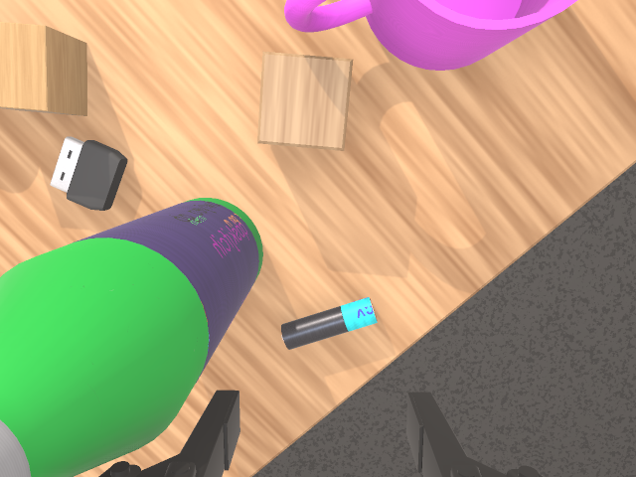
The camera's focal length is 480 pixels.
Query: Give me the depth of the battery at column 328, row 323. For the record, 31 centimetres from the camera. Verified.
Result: The depth of the battery at column 328, row 323 is 31 centimetres.
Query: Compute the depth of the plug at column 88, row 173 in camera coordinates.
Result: Measured from the camera, the plug at column 88, row 173 is 29.9 centimetres away.
